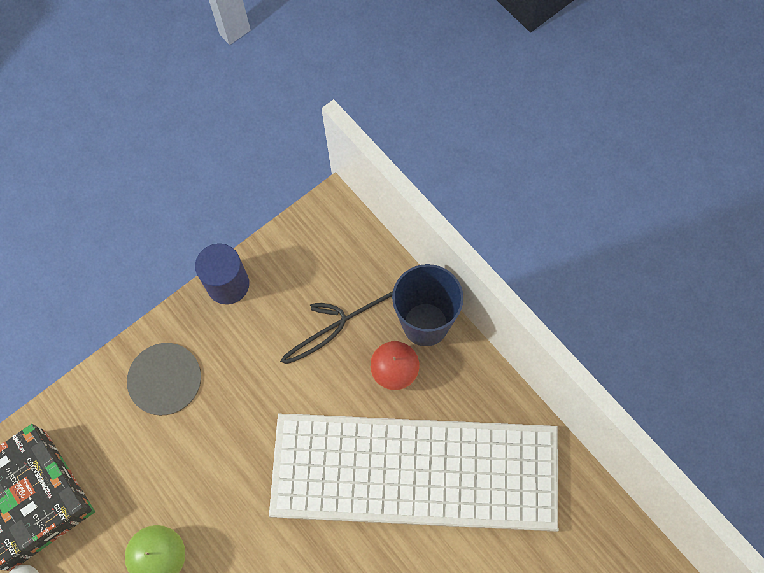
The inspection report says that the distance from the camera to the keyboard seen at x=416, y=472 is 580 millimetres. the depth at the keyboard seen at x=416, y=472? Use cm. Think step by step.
Depth = 58.0 cm (from the question)
So the depth is 58.0 cm.
